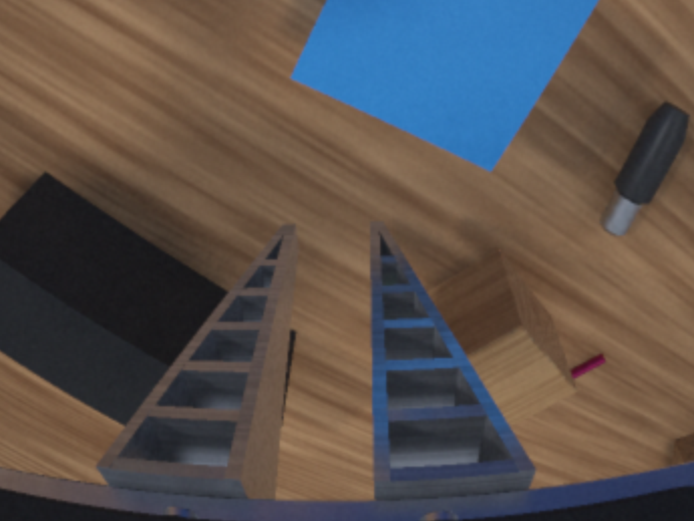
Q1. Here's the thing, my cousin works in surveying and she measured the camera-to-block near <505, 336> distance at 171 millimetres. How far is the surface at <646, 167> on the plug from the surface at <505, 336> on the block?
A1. about 72 millimetres

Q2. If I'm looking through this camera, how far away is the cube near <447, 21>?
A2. about 109 millimetres

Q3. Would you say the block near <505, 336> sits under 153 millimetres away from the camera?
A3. no

